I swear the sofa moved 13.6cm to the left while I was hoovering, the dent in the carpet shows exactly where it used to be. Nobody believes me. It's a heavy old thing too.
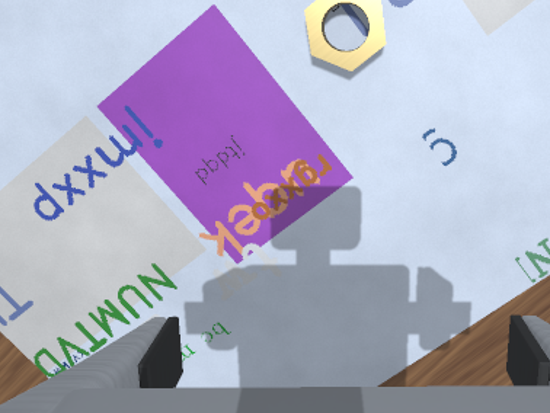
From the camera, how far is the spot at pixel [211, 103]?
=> 25.4cm.
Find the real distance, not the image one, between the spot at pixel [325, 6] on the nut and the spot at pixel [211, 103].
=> 7.2cm.
